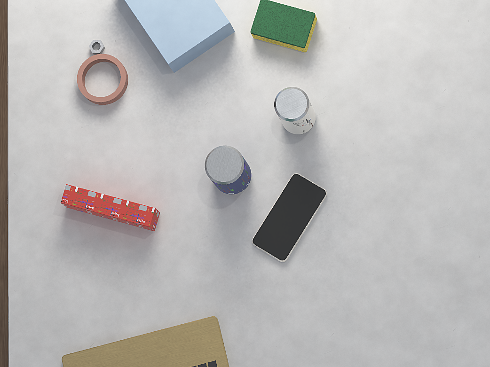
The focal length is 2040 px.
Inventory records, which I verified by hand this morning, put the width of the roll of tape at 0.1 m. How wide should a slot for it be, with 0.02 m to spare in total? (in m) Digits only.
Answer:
0.12
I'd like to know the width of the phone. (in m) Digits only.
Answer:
0.08
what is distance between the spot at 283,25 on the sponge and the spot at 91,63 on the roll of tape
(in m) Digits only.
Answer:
0.38
